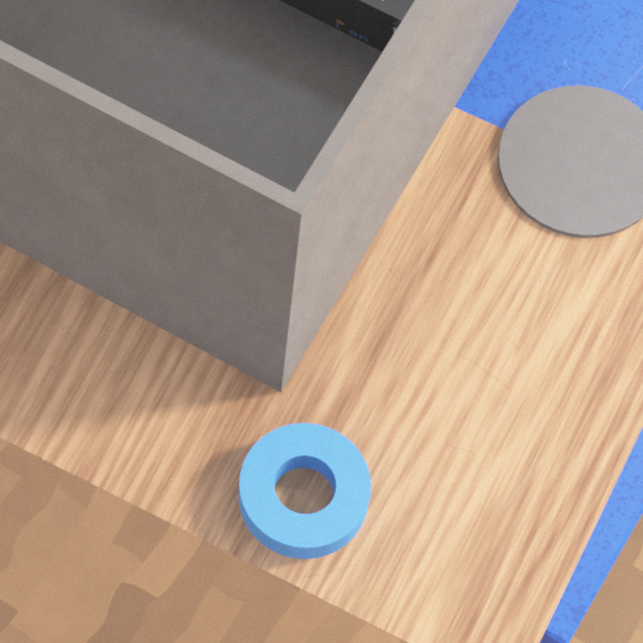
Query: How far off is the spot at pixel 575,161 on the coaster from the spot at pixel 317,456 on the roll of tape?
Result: Close to 0.23 m.
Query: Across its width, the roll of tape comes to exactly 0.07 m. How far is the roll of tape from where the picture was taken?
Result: 1.33 m.
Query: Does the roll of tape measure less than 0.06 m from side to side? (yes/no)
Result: no
